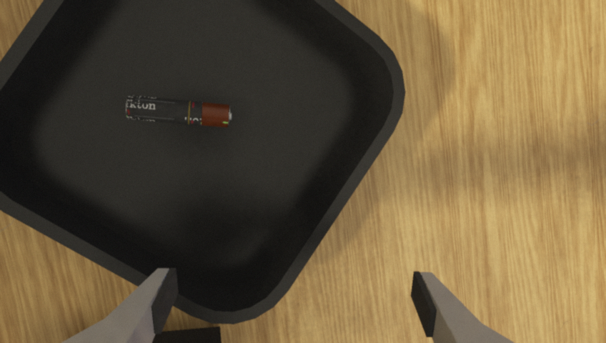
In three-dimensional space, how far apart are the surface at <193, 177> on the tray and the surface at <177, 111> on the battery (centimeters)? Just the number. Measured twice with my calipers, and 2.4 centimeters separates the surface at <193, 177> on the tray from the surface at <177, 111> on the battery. 2.4
